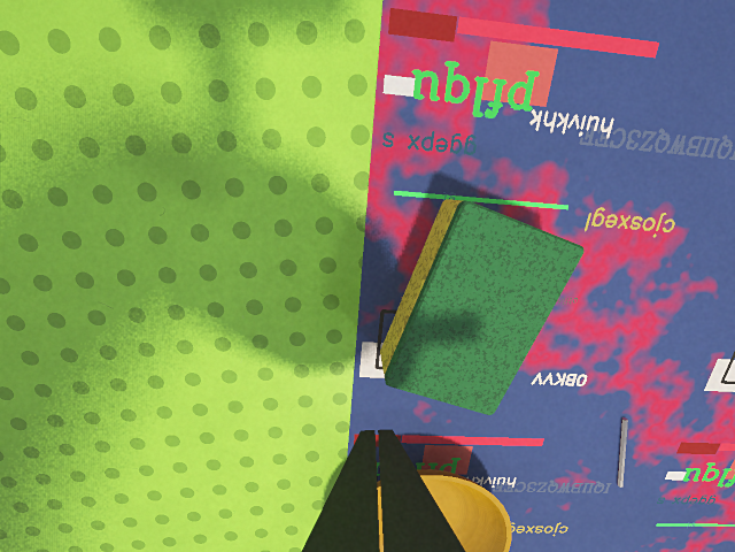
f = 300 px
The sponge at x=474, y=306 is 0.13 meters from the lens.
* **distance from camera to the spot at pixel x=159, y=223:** 0.14 meters
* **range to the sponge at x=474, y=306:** 0.13 meters
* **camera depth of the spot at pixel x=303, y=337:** 0.16 meters
